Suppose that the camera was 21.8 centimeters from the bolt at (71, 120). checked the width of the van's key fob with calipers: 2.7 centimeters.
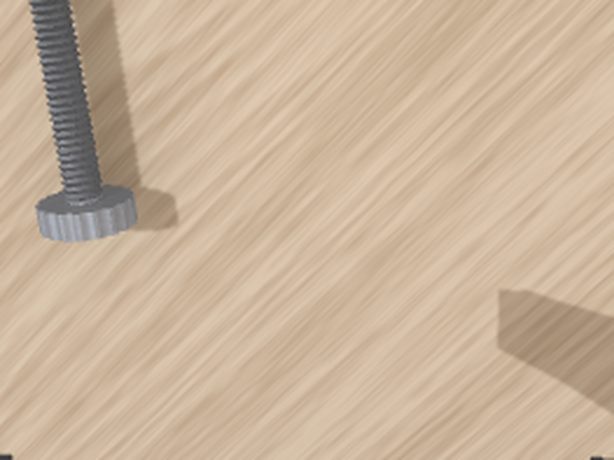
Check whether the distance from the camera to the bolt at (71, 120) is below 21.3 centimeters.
No.
